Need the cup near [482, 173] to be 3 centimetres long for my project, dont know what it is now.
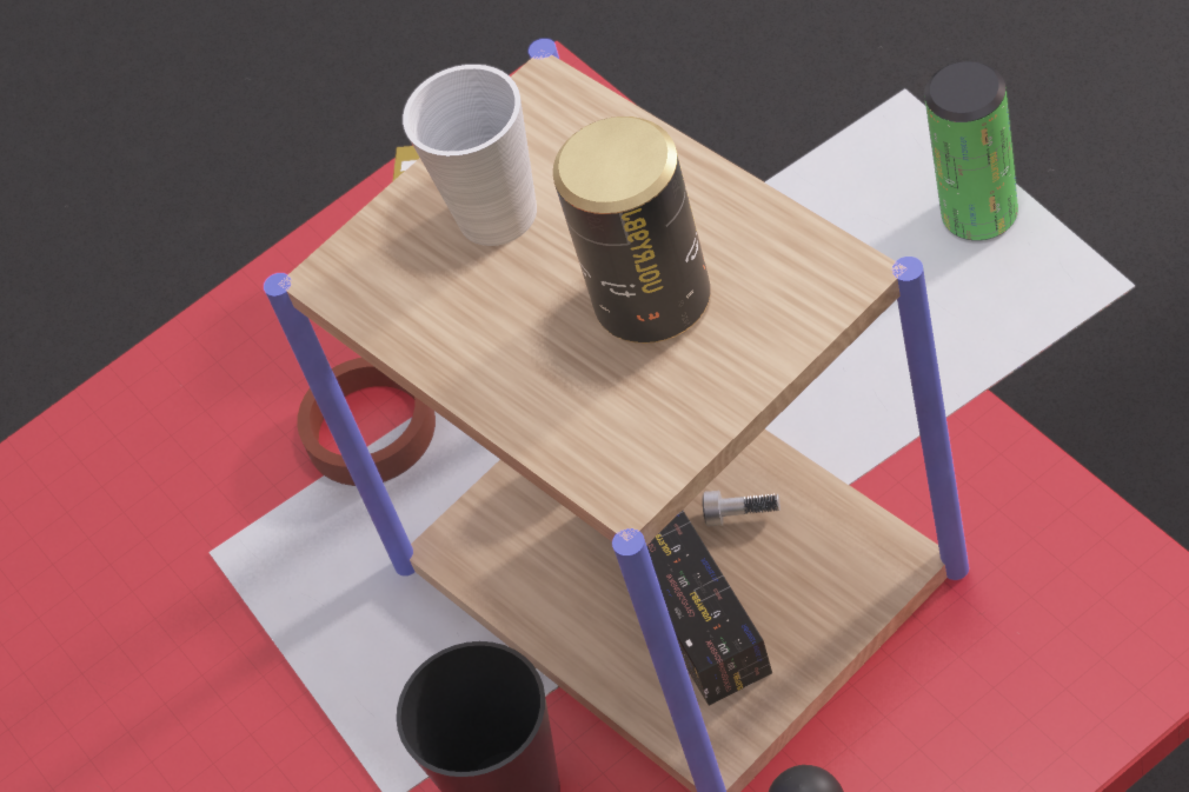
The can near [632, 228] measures 6 centimetres across.
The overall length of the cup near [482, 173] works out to 10 centimetres.
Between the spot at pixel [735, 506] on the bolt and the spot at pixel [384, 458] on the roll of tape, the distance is 25 centimetres.
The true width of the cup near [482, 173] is 6 centimetres.
